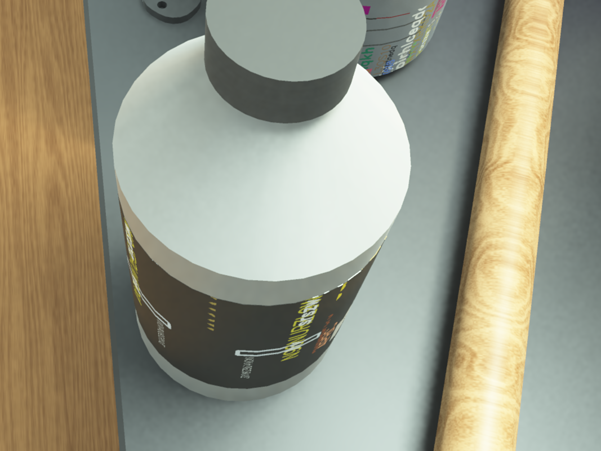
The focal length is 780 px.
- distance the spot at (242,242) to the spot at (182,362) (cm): 8.1
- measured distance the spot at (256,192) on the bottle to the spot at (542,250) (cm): 17.1
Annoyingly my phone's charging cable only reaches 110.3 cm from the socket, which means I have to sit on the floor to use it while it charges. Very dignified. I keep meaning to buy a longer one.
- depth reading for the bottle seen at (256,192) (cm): 15.9
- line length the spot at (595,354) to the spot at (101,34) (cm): 22.5
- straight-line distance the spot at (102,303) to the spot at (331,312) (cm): 88.9
